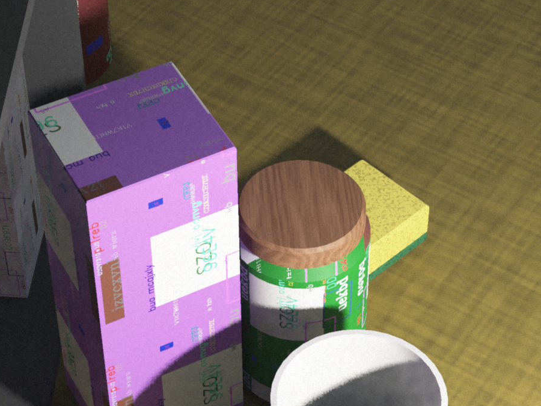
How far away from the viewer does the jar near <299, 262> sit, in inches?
Around 34.3 inches

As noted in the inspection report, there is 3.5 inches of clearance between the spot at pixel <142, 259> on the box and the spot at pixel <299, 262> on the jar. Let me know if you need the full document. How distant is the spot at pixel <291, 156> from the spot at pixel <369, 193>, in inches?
Around 3.3 inches

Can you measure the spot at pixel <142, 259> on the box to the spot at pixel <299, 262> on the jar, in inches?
3.5 inches

